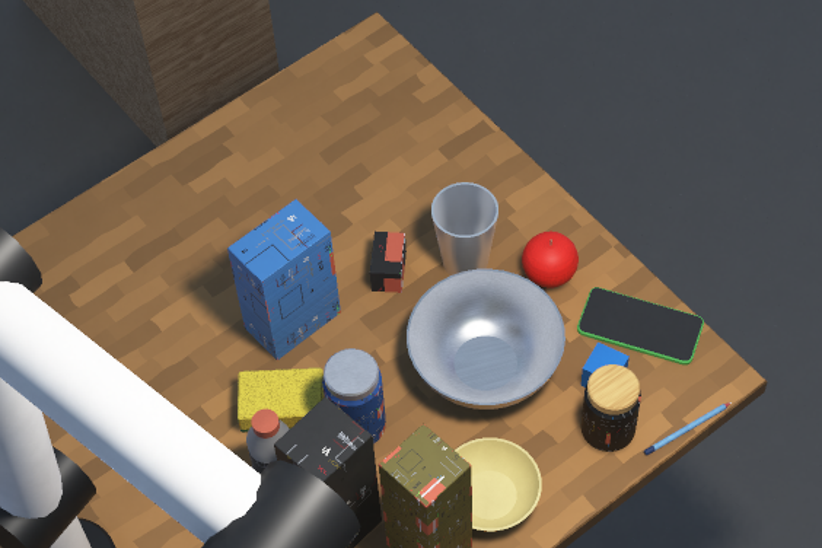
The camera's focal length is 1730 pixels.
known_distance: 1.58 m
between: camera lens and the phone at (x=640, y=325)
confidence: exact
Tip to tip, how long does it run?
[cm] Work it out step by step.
Distance from the camera ≈ 158.0 cm (your figure)
Edges: (583, 309), (697, 342)
Size in pixels = √((697 - 583)² + (342 - 309)²) = 119 px
Real size = distance from the camera × size in pixels / focal length = 158.0 × 119 / 1730 = 10.9 cm
